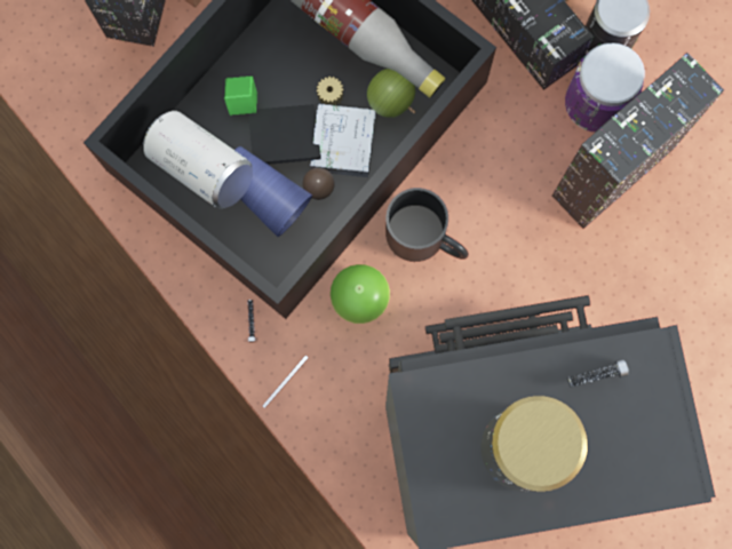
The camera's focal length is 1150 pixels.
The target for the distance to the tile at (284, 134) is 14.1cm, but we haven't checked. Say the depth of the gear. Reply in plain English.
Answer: The gear sits 147.7cm from the camera.
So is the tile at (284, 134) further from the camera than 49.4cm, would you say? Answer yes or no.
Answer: yes
